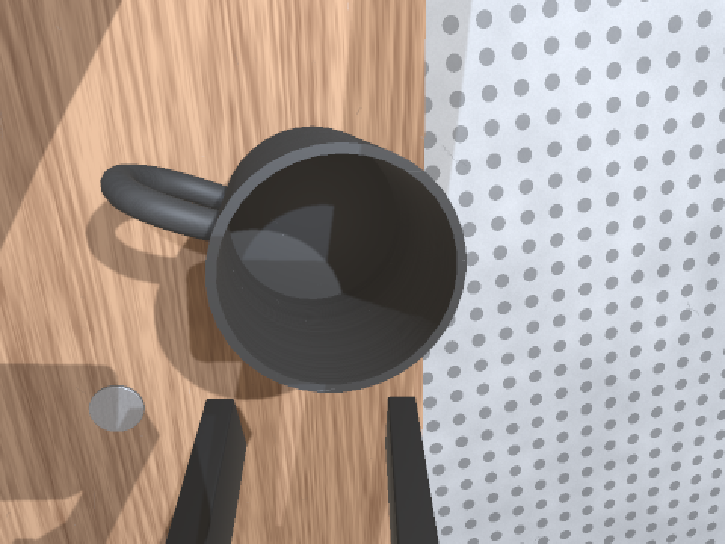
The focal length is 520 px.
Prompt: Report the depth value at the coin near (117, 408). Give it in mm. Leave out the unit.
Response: 233

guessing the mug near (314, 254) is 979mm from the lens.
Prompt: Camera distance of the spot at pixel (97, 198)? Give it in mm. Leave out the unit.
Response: 205

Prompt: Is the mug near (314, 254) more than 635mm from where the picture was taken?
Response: No

